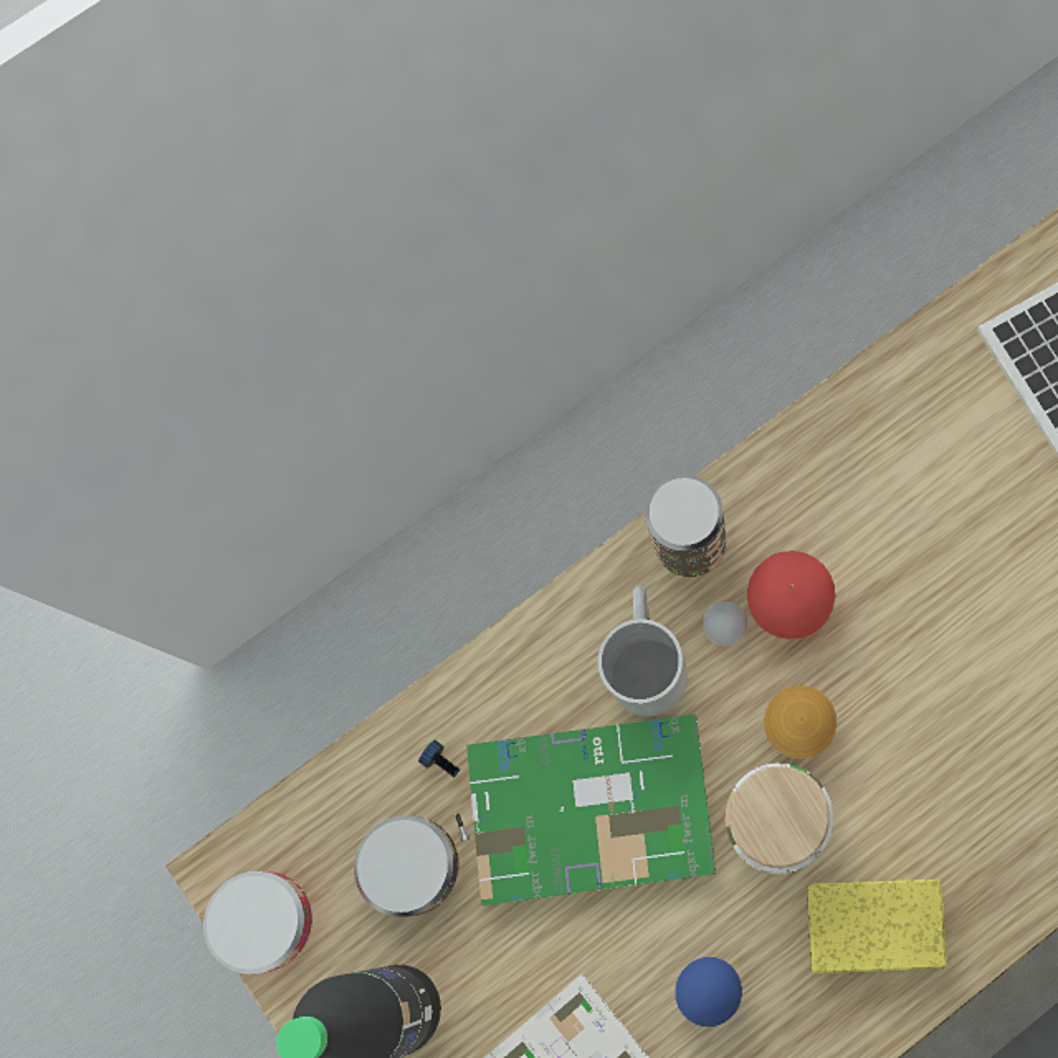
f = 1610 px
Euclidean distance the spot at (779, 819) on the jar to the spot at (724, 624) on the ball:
0.6 ft.
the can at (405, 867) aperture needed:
0.3 ft.
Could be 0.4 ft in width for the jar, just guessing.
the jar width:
0.3 ft.
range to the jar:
4.3 ft.
